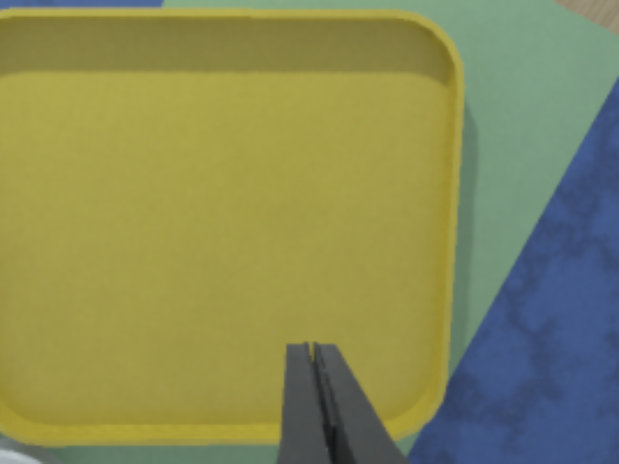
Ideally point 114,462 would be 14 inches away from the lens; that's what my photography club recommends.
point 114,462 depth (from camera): 18.5 inches
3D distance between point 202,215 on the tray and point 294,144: 2.9 inches
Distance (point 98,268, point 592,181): 12.6 inches
